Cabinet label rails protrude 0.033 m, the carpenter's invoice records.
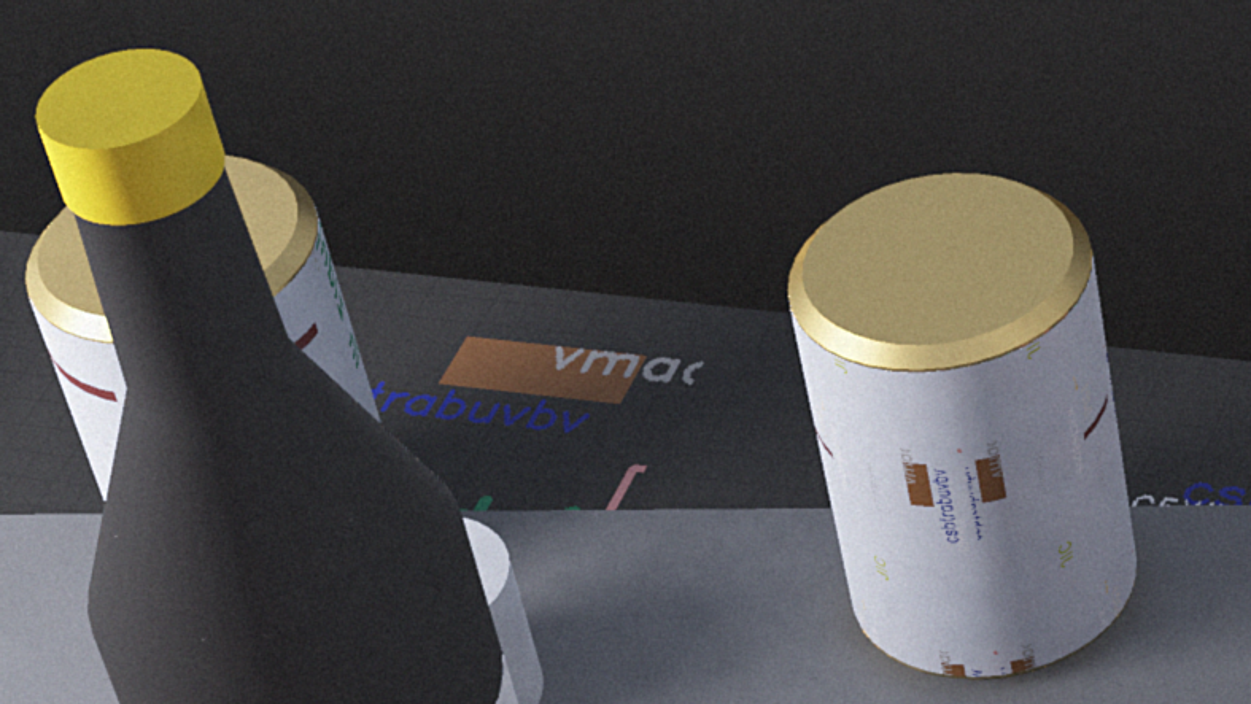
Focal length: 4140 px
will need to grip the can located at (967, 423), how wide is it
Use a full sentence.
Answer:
The true width of the can located at (967, 423) is 0.072 m.
